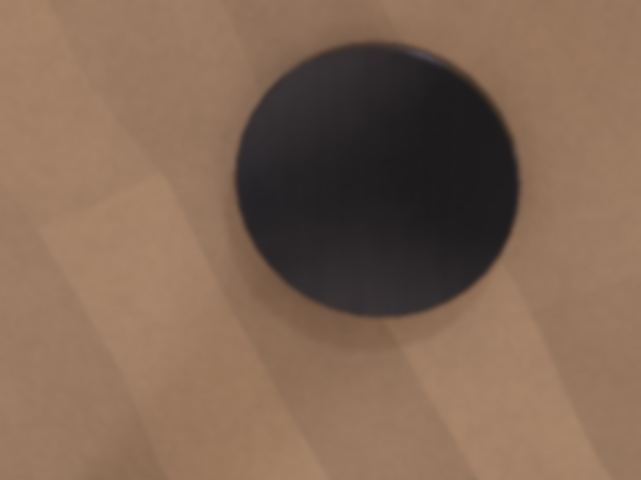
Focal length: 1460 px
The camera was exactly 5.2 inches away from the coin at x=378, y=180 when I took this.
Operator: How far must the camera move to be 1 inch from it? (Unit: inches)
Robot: That comes to 4.2 inches.
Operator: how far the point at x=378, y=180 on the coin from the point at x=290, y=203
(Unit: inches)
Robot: 0.3 inches
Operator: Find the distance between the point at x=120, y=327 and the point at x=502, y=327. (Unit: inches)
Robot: Straight line: 1.4 inches.
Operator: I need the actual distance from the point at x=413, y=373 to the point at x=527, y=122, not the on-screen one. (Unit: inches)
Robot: It comes to 1.1 inches.
